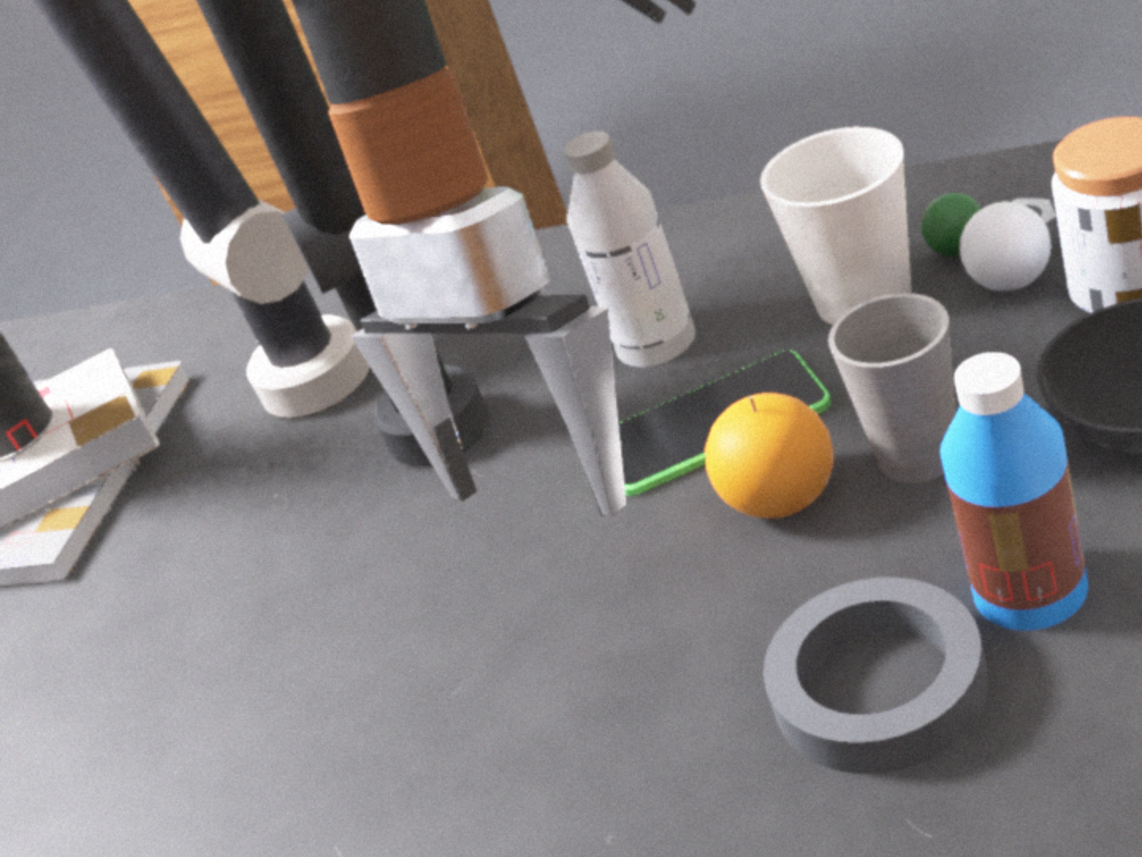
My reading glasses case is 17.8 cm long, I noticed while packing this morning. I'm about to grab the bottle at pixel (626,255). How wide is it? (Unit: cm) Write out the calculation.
Depth ≈ 104.6 cm
Edges: (583, 261), (662, 235)
Size in the image = √((662 - 583)² + (261 - 235)²) = 83 px
Focal length ≈ 1590 px
True size = depth × size in the image / focal length = 104.6 × 83 / 1590 = 5.5 cm
